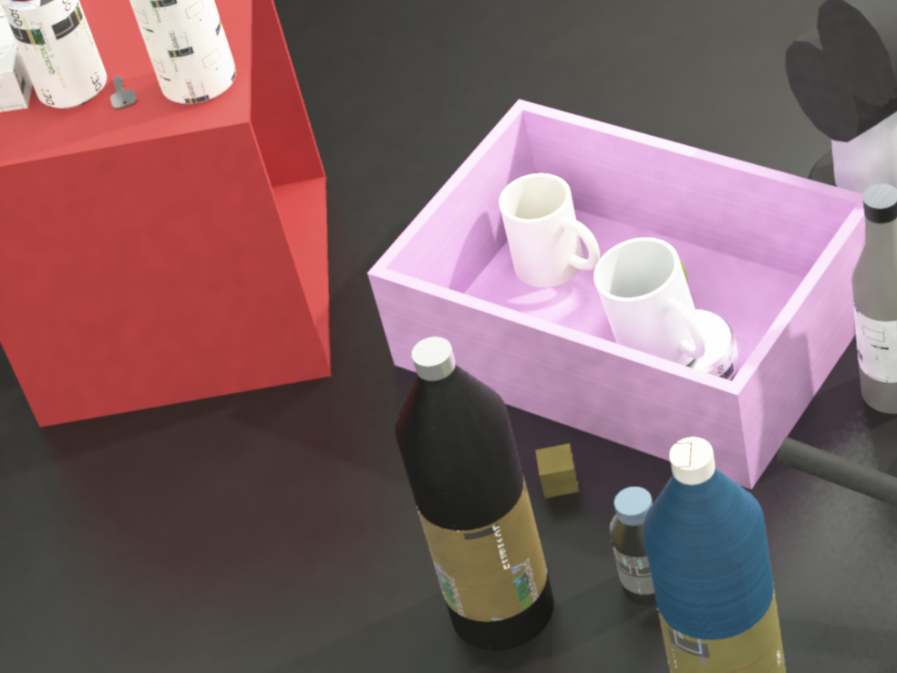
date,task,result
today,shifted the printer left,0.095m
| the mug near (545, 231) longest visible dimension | 0.11m |
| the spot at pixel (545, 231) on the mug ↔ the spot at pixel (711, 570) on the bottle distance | 0.59m |
